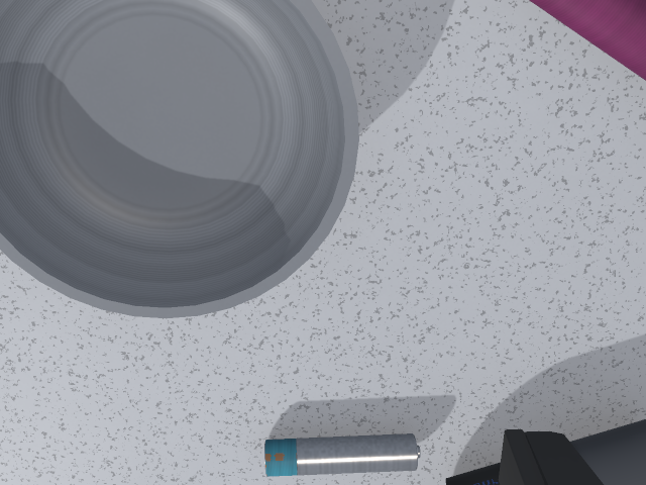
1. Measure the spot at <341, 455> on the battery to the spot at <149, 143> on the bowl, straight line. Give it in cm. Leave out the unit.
10
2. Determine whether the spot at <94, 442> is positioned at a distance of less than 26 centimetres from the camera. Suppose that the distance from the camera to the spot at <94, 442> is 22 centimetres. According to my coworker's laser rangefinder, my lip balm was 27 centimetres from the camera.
yes
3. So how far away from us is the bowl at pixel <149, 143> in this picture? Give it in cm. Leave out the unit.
17
